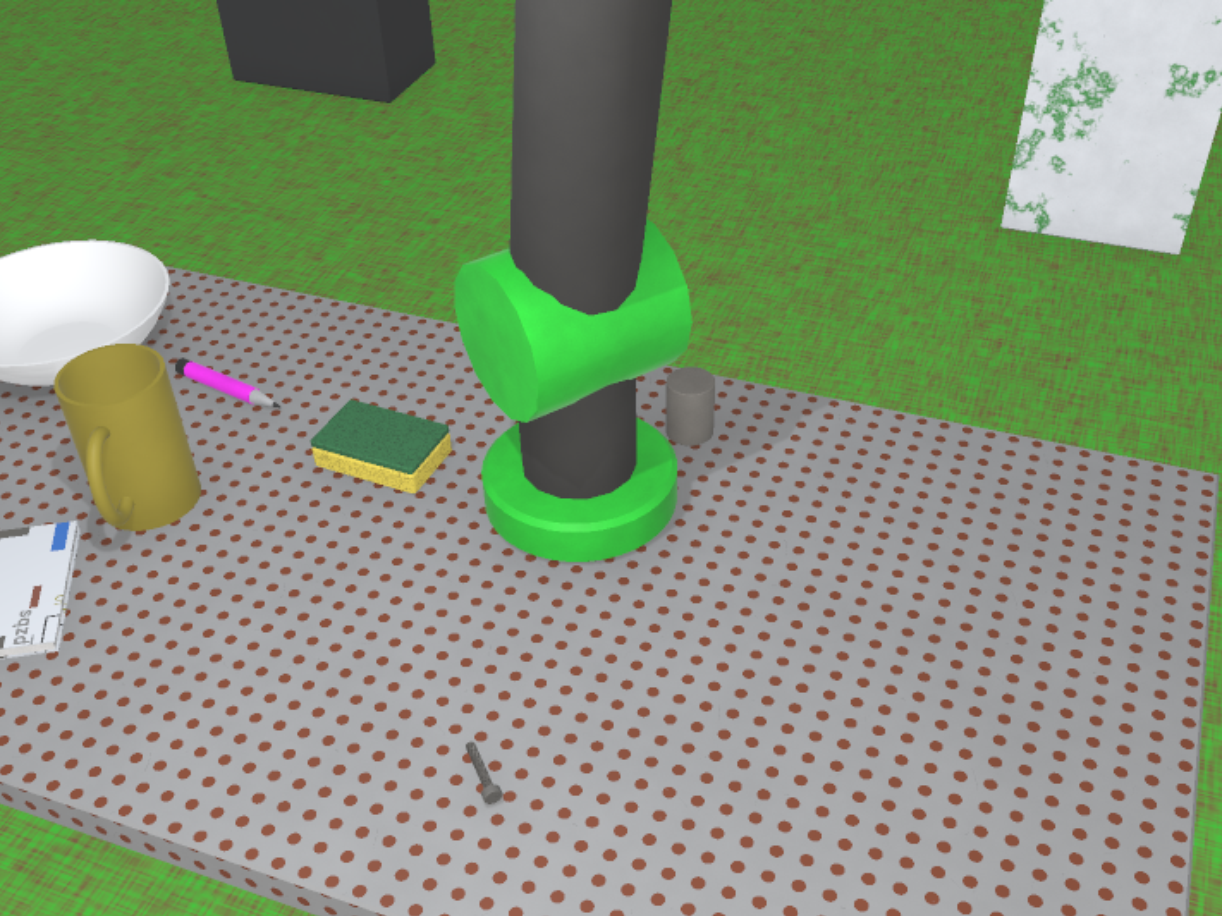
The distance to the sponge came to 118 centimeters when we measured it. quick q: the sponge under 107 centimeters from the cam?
No
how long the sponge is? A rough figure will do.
11 centimeters
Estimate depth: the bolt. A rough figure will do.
92 centimeters
